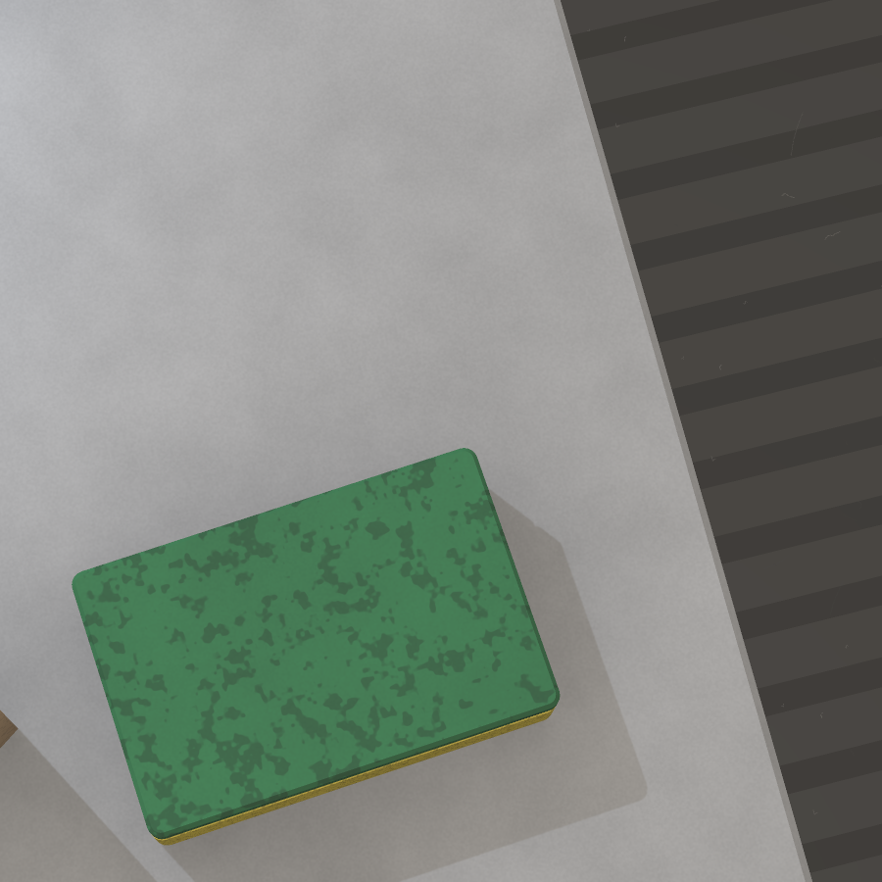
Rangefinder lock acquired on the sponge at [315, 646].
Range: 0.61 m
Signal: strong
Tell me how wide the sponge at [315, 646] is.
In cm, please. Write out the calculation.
Distance from the camera ≈ 61.0 cm (given)
Opposite edges: (270, 510), (360, 781)
Span in pixels = √((360 − 270)² + (781 − 510)²) = 286 px
Focal length ≈ 2680 px
Real span = distance from the camera × span in pixels ÷ focal length = 61.0 × 286 ÷ 2680 = 6.5 cm
